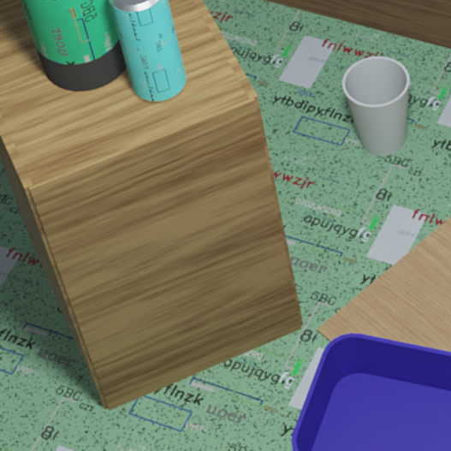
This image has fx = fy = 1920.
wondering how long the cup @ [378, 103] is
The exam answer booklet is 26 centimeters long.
12 centimeters.
